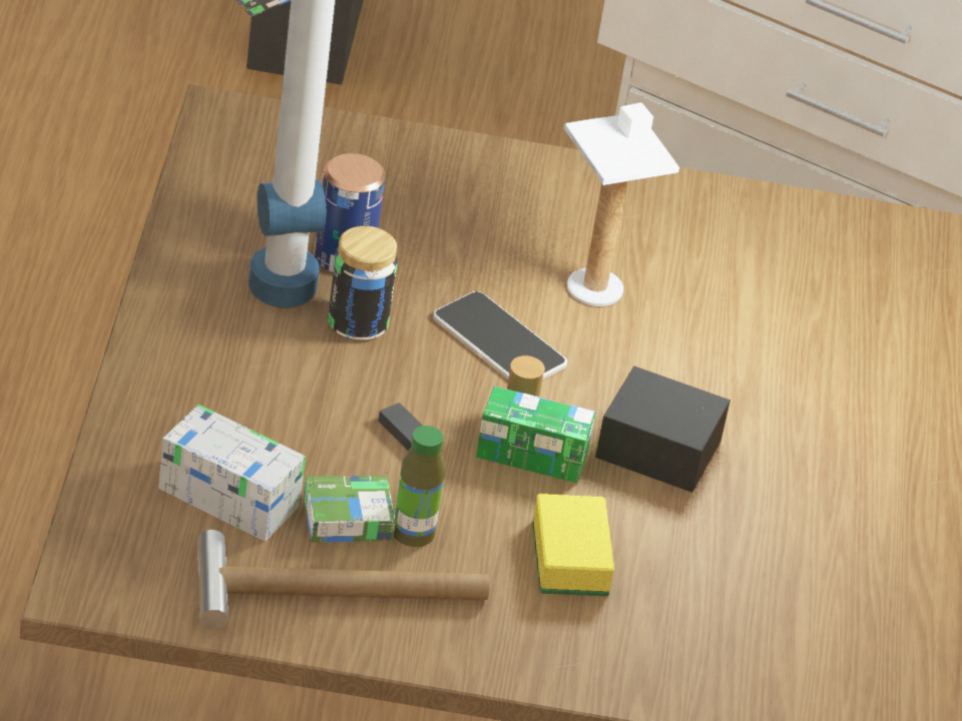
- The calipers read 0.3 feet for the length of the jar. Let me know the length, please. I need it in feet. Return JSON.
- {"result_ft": 0.3}
